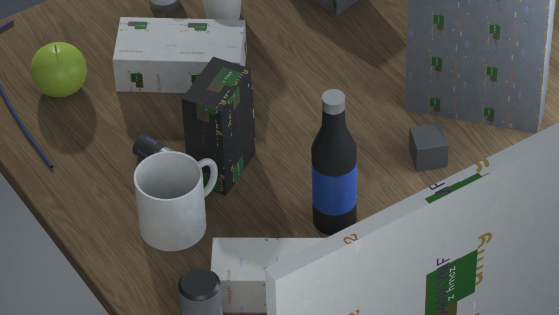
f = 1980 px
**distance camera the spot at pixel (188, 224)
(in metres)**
2.66 m

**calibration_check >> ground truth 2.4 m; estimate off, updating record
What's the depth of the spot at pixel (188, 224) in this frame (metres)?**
2.4 m

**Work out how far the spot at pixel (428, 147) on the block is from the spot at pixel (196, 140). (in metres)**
0.29 m

